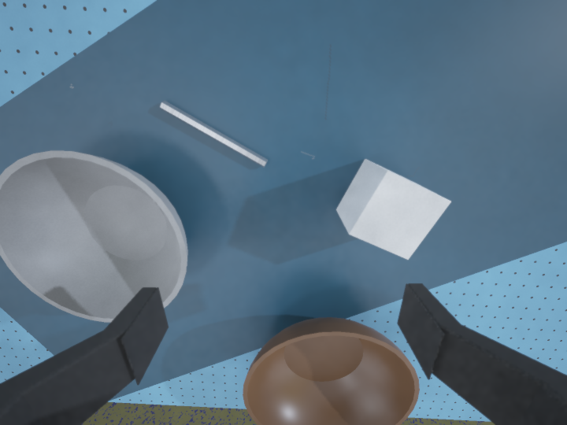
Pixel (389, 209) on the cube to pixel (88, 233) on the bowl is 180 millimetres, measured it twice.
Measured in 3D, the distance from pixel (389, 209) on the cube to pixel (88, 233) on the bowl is 180 millimetres.
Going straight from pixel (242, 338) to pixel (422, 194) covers 165 millimetres.
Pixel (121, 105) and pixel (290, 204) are 108 millimetres apart.
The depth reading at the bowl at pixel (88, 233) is 157 millimetres.
